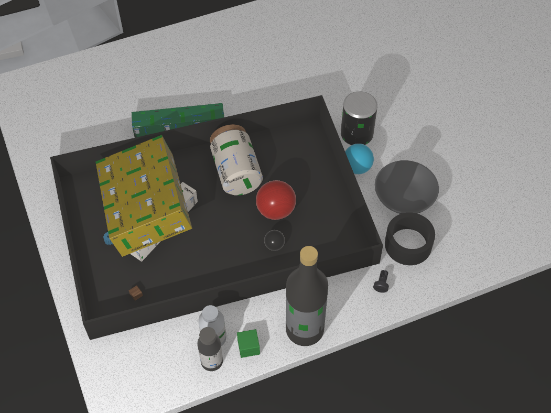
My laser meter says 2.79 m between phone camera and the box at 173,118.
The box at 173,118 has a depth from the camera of 2.79 m.
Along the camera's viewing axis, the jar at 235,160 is 2.62 m out.
